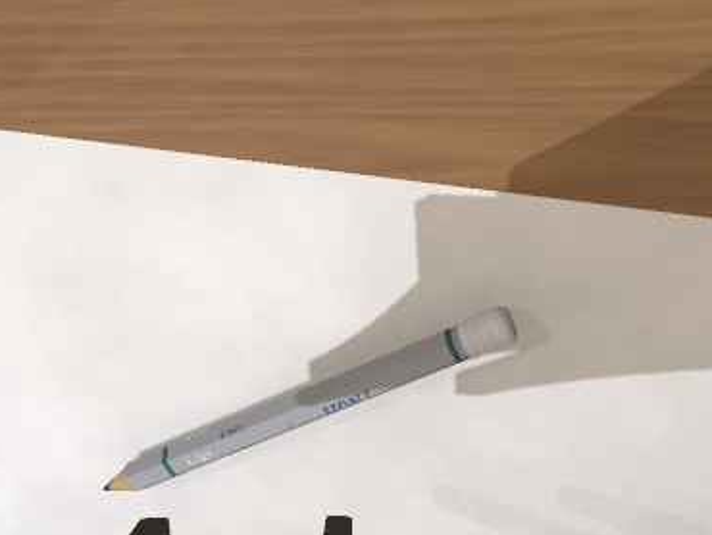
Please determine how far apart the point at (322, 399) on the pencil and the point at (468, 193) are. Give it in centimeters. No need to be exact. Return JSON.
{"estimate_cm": 7}
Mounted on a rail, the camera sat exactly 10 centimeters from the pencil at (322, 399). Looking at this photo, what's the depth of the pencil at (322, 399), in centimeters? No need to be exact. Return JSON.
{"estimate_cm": 10}
